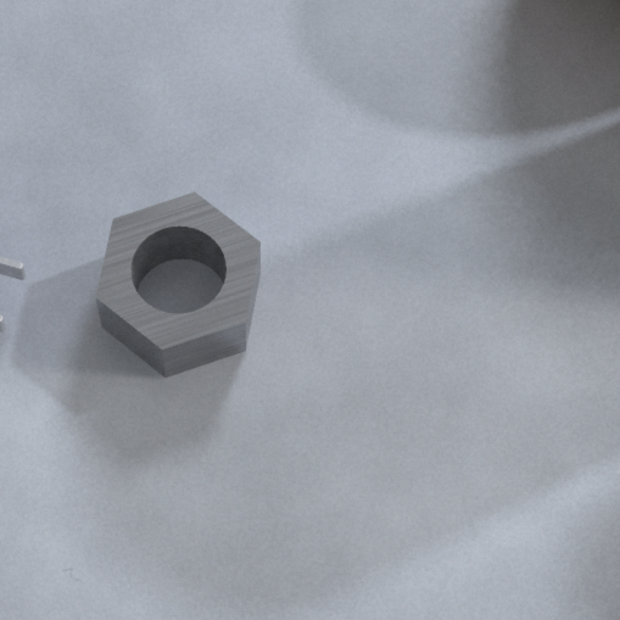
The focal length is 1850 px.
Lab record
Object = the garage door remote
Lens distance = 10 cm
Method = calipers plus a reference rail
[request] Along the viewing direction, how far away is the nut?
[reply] Its depth is about 40 cm.
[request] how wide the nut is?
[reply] 3.3 cm
